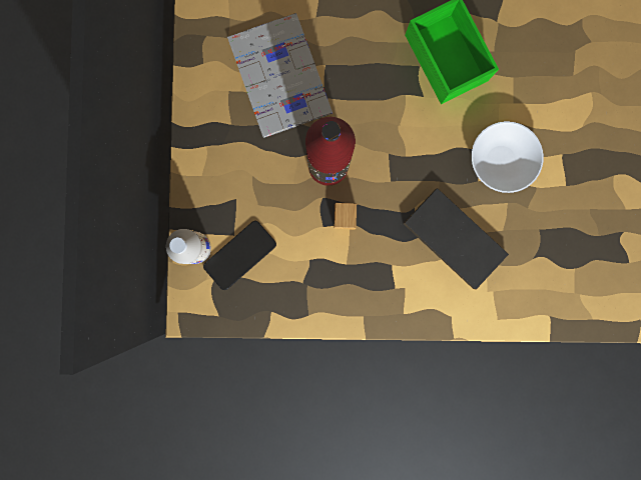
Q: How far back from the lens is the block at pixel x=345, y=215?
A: Roughly 113.1 cm.
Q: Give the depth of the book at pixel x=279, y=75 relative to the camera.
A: Roughly 117.5 cm.
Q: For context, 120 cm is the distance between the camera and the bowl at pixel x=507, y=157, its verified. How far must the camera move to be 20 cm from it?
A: 100 cm.
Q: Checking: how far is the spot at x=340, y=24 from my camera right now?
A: Roughly 121.8 cm.
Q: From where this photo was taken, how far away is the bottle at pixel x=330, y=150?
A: Roughly 92.7 cm.
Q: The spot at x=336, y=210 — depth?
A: Roughly 115.5 cm.
